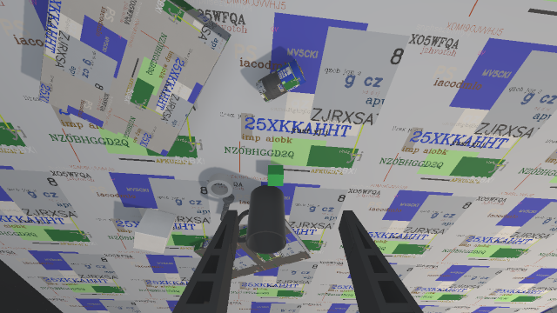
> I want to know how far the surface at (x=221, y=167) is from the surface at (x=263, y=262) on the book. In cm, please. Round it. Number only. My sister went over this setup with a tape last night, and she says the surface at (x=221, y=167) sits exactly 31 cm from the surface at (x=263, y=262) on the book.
31
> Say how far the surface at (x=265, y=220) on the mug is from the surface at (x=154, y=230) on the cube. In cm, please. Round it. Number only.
23
